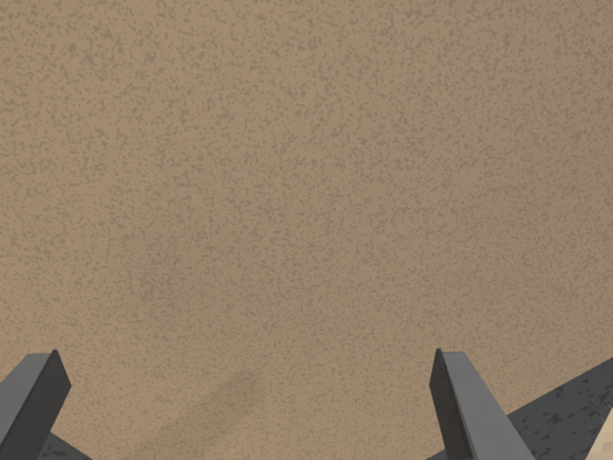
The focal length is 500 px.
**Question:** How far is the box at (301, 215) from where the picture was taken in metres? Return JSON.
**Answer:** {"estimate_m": 0.166}

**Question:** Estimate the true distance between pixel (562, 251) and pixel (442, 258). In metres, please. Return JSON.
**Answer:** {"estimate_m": 0.046}

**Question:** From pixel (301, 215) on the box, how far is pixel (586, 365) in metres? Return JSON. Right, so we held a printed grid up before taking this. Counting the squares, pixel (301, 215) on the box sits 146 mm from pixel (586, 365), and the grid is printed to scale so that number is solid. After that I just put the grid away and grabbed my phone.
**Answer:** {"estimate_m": 0.146}

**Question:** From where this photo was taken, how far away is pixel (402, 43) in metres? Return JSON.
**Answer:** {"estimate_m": 0.146}

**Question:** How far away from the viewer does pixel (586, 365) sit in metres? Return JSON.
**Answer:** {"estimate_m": 0.216}

